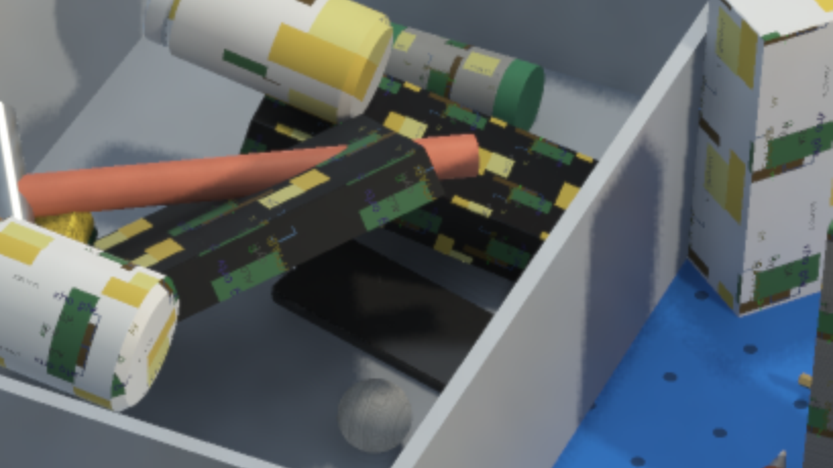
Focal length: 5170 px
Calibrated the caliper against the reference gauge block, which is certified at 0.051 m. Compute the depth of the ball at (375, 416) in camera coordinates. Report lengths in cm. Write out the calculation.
True size ≈ 4.1 cm
Endpoints: (339, 416), (410, 416)
Size in the image = 410 - 339 = 71 px
Depth = focal length * true size / size in the image = 5170 * 4.1 / 71 = 298.5 cm
